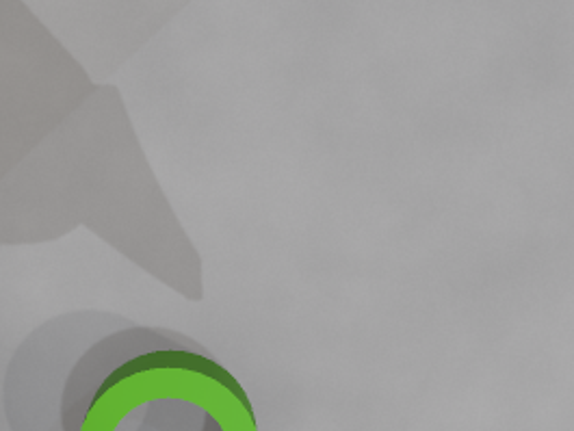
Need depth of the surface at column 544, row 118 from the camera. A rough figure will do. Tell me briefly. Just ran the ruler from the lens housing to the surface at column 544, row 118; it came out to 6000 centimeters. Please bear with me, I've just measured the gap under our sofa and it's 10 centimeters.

Roughly 27 centimeters. The 6000 centimeters figure must have the wrong number or unit.

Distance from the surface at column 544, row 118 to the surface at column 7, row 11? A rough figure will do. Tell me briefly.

approx 15 centimeters

